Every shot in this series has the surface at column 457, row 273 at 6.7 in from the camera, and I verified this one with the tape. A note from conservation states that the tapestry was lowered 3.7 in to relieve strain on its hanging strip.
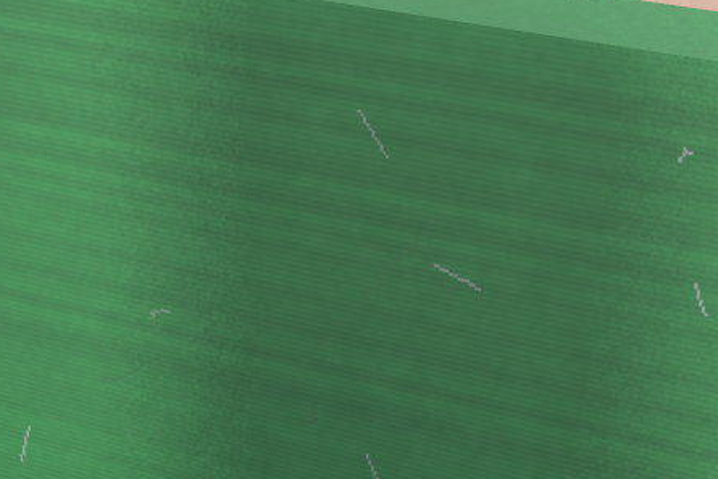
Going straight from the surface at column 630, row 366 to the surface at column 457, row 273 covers 0.7 in.
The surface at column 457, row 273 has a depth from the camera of 6.7 in.
